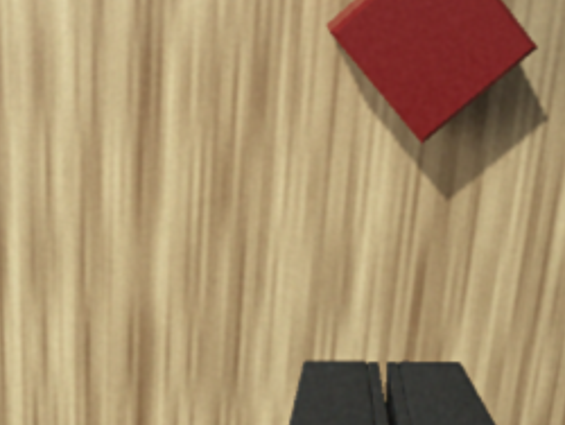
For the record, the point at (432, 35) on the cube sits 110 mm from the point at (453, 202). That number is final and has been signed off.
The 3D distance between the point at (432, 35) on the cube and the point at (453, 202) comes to 110 mm.
